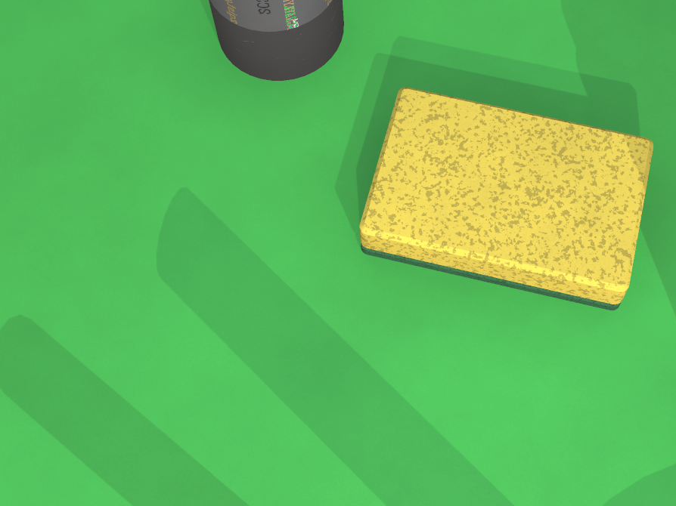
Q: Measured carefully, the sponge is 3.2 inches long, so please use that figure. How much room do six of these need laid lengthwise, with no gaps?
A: That would be 19.2 inches.
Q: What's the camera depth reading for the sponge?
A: Depth: 13.8 inches.
